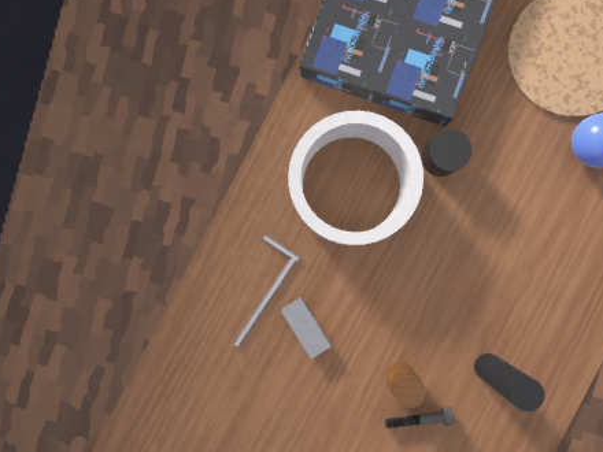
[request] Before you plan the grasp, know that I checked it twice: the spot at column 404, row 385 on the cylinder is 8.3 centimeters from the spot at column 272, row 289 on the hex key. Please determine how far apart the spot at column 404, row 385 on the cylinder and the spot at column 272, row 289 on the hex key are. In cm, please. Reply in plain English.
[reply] Straight line: 8.3 centimeters.
